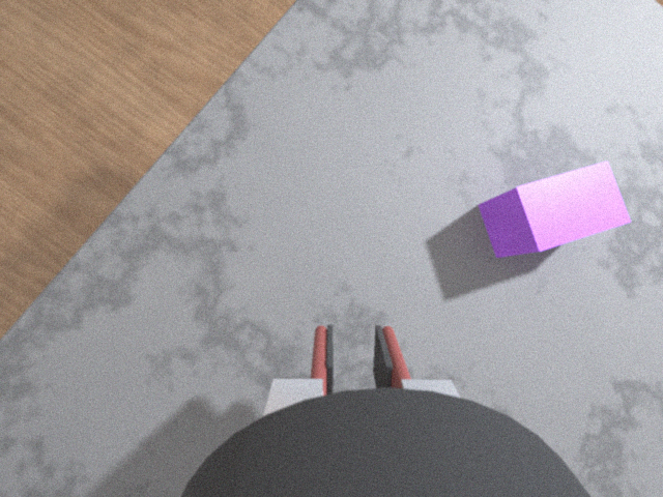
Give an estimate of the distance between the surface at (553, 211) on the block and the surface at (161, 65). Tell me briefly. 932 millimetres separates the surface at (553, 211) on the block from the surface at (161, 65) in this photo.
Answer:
The stated value is 932 millimetres.
